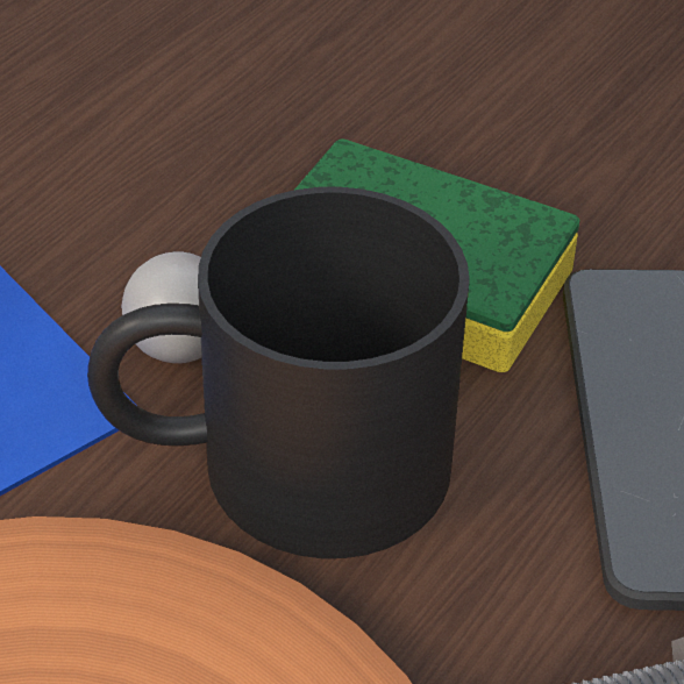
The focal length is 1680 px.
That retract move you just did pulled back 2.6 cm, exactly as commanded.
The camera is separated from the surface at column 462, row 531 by 55.4 cm.
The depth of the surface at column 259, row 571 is 51.5 cm.
